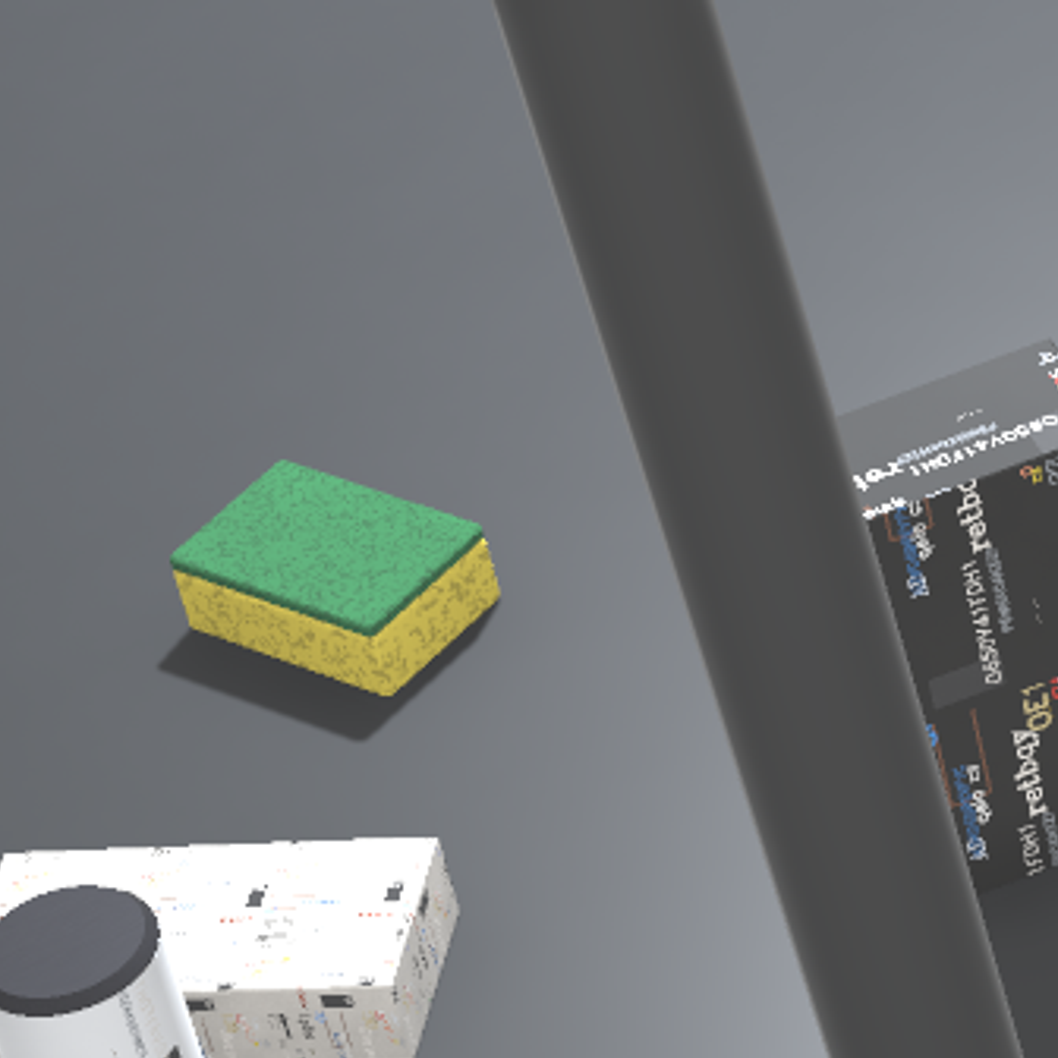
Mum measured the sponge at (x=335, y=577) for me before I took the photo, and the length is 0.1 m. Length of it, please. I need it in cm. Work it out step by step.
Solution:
Real size: about 10.0 cm, as given
No estimate is needed, so the answer is 10.0 cm.
